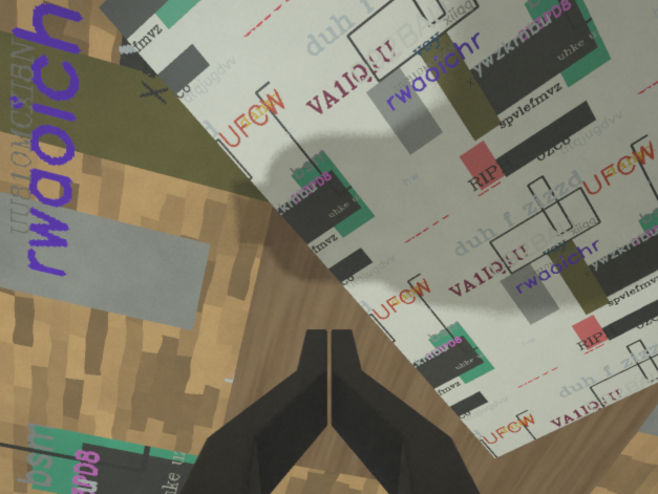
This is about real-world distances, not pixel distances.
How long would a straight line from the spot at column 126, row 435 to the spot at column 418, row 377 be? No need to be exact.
Approx. 17 cm.
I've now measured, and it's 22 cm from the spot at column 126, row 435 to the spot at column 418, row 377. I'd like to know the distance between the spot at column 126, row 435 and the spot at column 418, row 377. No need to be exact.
22 cm.
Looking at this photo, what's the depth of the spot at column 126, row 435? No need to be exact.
Approx. 40 cm.
